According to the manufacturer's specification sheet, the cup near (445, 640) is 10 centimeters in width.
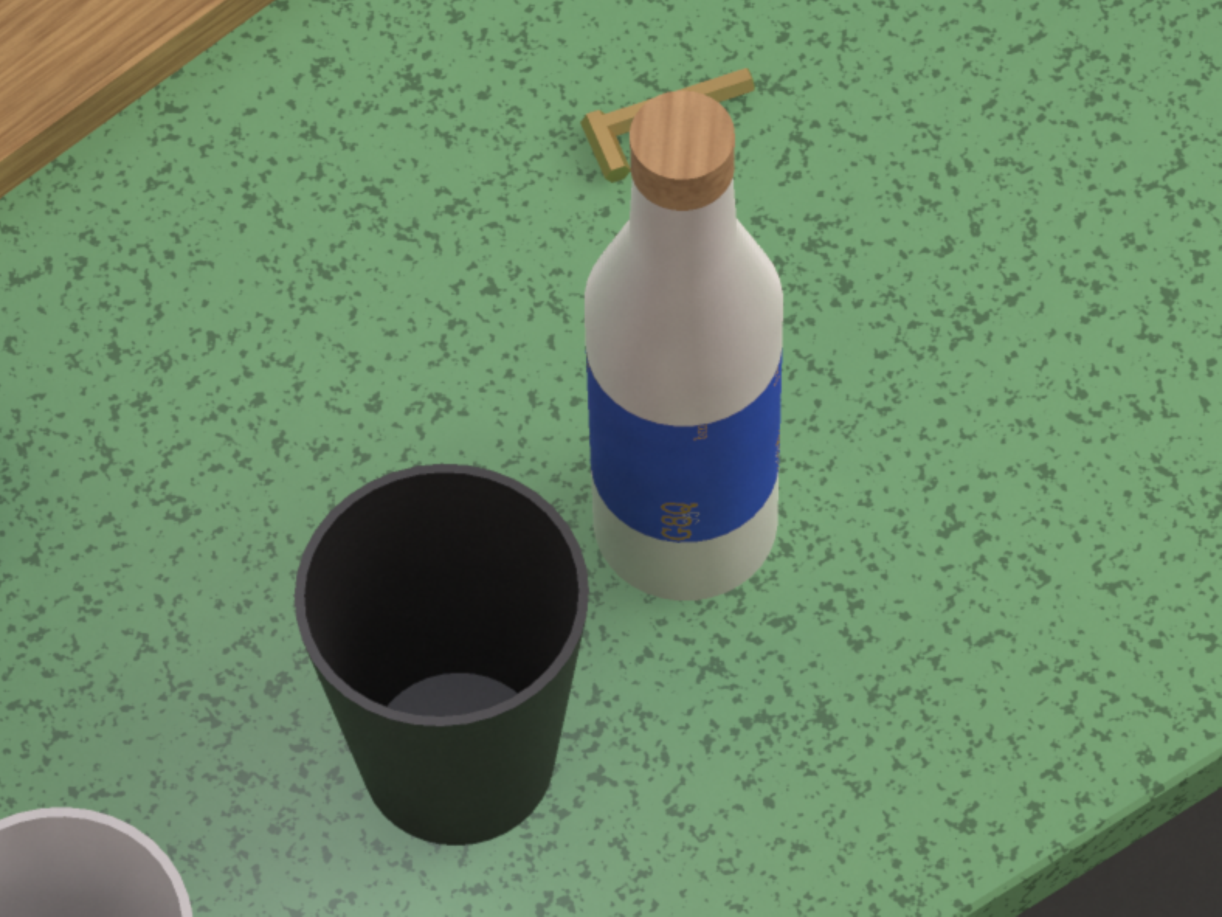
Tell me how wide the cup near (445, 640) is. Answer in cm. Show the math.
True size = 10.0 cm (given)
Answer: 10.0 cm
